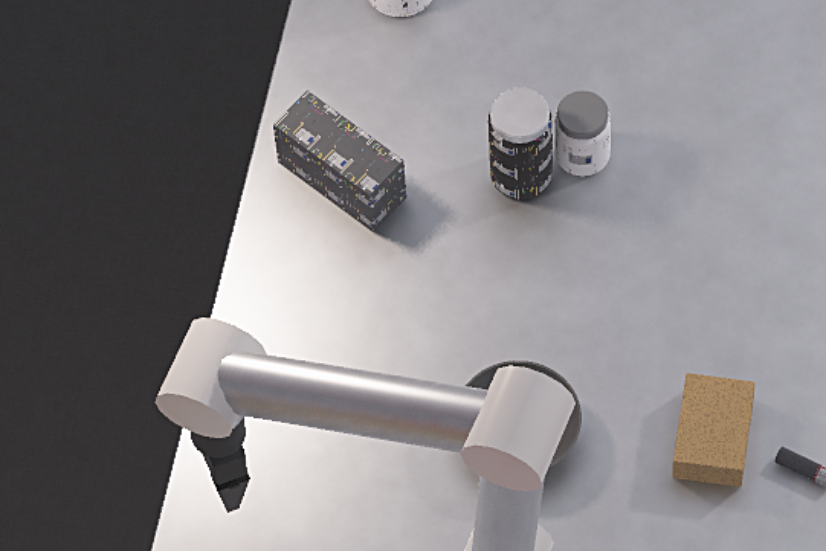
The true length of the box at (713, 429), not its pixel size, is 0.12 metres.
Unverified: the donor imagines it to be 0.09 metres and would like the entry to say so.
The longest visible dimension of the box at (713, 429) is 0.12 metres.
